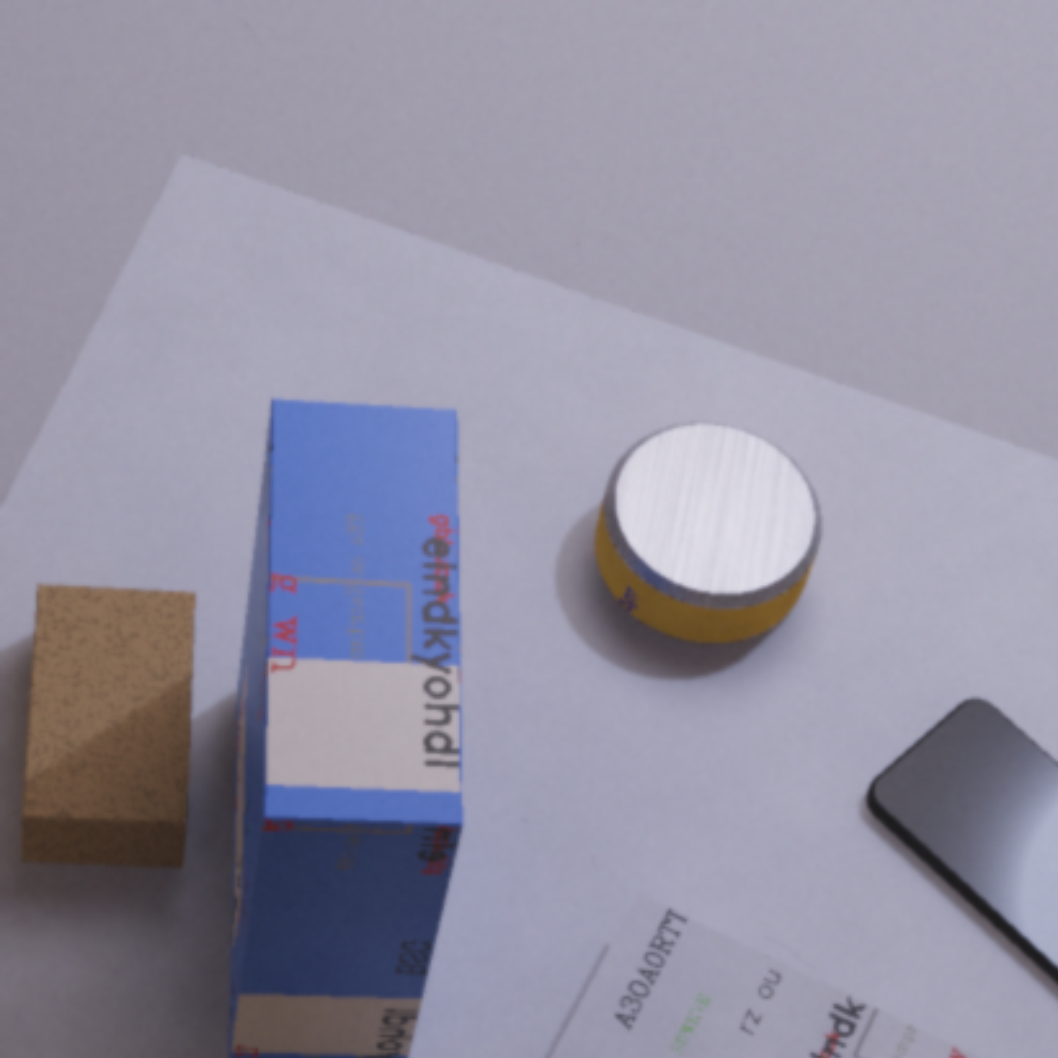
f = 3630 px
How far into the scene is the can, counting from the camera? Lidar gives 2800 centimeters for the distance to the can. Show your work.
2800 centimeters can't be right, so I'll go by the picture.
True size ≈ 8.3 cm
Endpoints: (605, 499), (810, 567)
Apparent size = sqrt((810 - 605)^2 + (567 - 499)^2) = 216 px
Distance from the camera = focal length * true size / apparent size = 3630 * 8.3 / 216 = 139.5 cm
